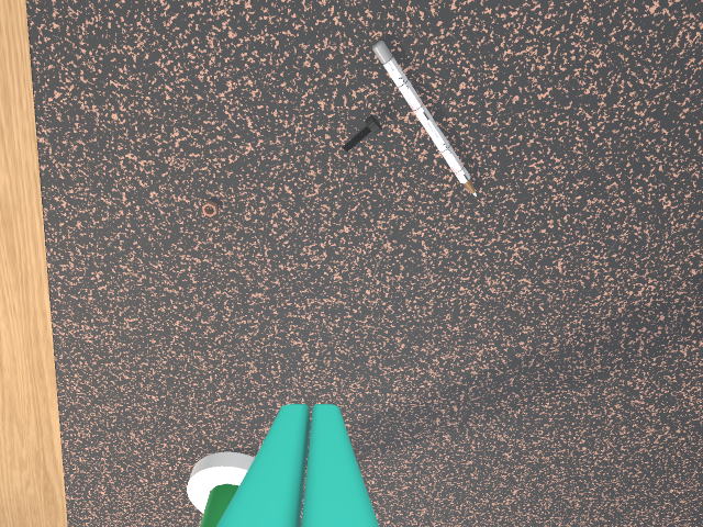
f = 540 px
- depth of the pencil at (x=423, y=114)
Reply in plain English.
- 35 cm, roughly.
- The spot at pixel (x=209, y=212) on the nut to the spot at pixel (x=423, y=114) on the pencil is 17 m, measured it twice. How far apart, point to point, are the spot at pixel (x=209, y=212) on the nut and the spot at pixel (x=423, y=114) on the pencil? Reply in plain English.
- Roughly 16.9 cm. The 17 m figure must have the wrong number or unit.
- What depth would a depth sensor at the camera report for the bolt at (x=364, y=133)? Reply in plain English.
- Roughly 35.8 cm.
